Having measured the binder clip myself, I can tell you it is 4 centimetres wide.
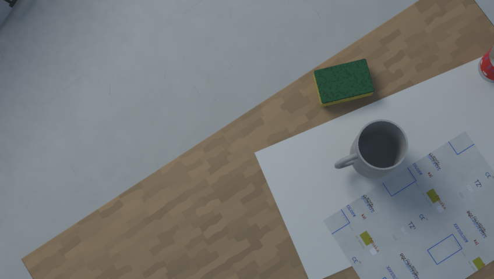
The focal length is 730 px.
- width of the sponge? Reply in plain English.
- Edge to edge, the sponge spans 7 centimetres.
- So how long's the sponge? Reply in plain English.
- Along its longest axis, the sponge measures 10 centimetres.
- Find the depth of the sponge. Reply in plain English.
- The sponge is at a depth of 128 centimetres.
